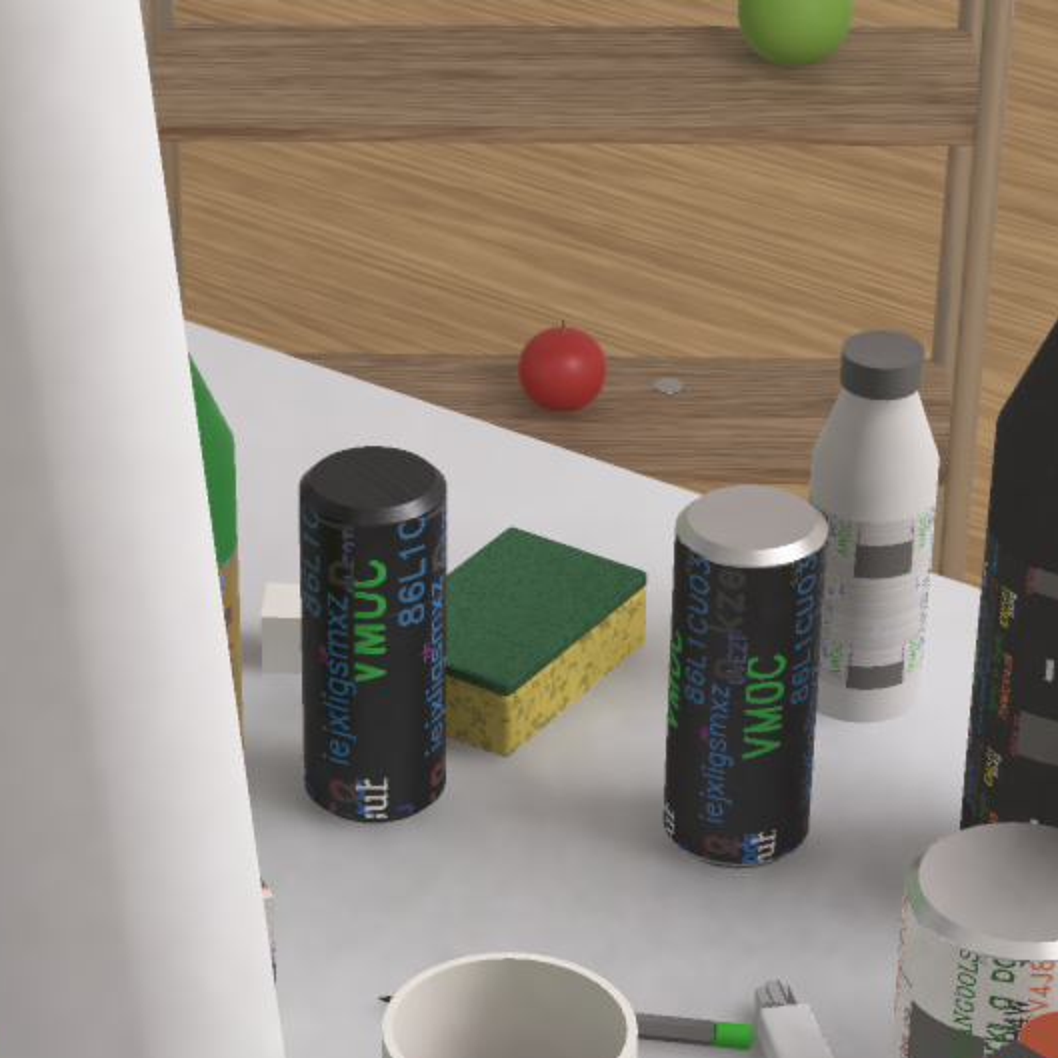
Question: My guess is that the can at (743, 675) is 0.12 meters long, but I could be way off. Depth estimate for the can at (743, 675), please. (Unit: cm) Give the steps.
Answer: True span ~ 14.0 cm
Opposite edges: (737, 867), (753, 487)
Apparent span = sqrt((753 - 737)**2 + (867 - 487)**2) = 380 px
Focal length ~ 4210 px
Depth = focal length * true span / apparent span = 4210 * 14.0 / 380 = 155.1 cm
